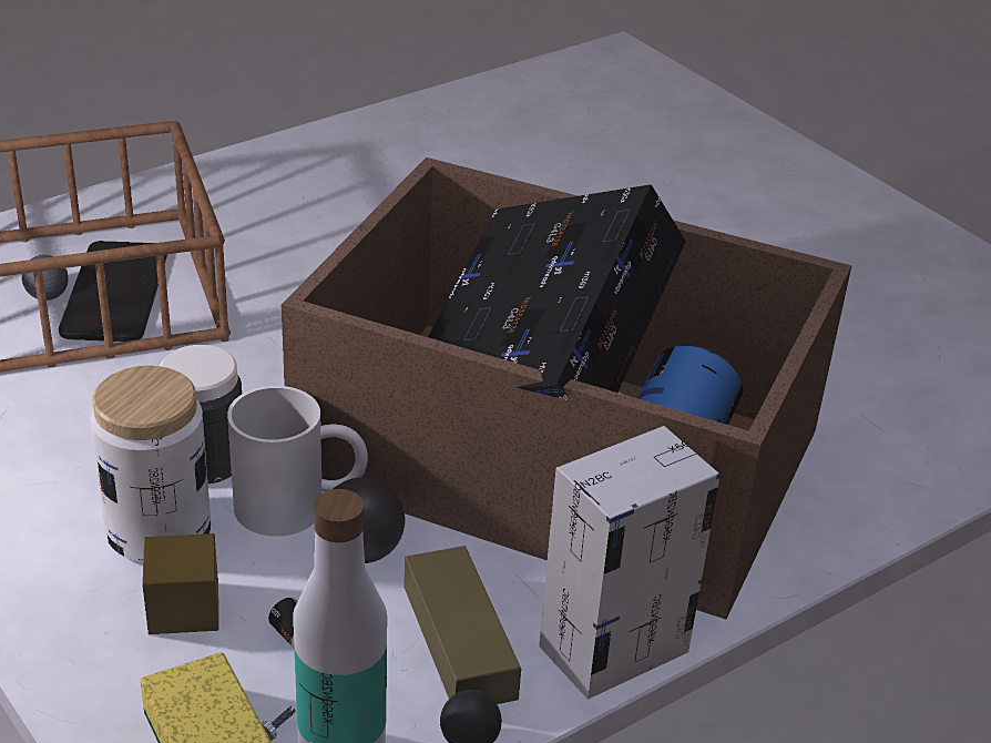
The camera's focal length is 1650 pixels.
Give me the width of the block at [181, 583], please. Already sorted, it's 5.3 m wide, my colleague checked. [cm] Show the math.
5.3 m can't be right, so I'll go by the picture.
Depth ≈ 119.8 cm
Edge pixels: (143, 585), (217, 582)
Apparent size = √((217 − 143)² + (585 − 582)²) = 74 px
True size = depth × apparent size / focal length = 119.8 × 74 / 1650 = 5.4 cm
